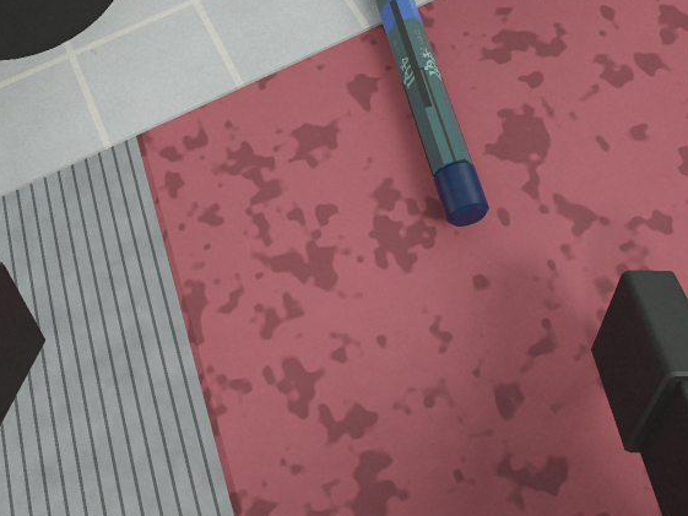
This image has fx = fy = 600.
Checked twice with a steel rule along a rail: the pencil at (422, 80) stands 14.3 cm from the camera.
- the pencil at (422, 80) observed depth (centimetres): 14.3
